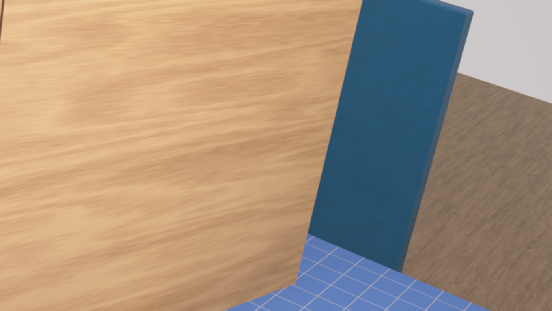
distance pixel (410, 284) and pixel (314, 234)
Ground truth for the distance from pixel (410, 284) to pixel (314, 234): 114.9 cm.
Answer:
114.9 cm.
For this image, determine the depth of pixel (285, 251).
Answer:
134.6 cm.
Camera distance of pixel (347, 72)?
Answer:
245.3 cm.
